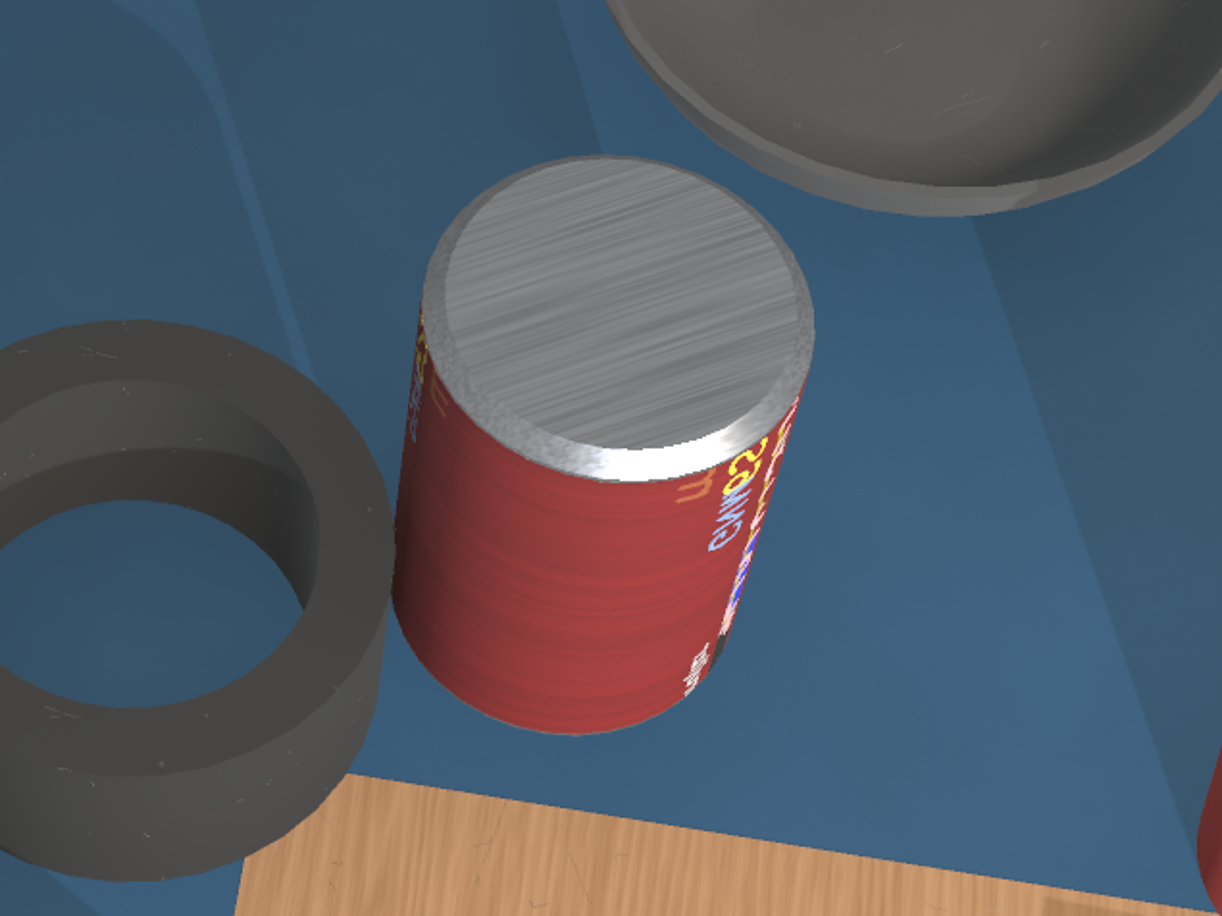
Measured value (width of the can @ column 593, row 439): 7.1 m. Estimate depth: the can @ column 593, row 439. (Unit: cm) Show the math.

7.1 m can't be right, so I'll go by the picture.
Physical span ≈ 7.1 cm
Edges: (408, 408), (774, 482)
Apparent span = √((774 − 408)² + (482 − 408)²) = 373 px
Focal length ≈ 3430 px
Distance from the camera = focal length × physical span ÷ apparent span = 3430 × 7.1 ÷ 373 = 65.3 cm
